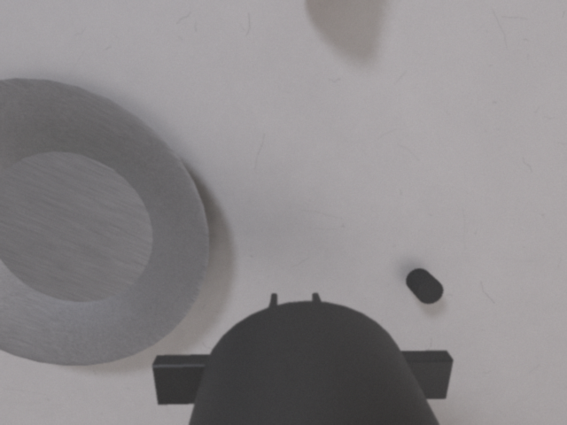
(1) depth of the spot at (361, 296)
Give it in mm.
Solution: approximately 222mm
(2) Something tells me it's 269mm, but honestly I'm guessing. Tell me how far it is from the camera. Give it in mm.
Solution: approximately 222mm
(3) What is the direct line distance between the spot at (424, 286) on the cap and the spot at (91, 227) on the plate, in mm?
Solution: approximately 210mm
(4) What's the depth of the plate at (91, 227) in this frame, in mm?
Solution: approximately 194mm
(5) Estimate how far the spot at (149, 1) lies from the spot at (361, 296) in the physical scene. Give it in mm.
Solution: approximately 217mm
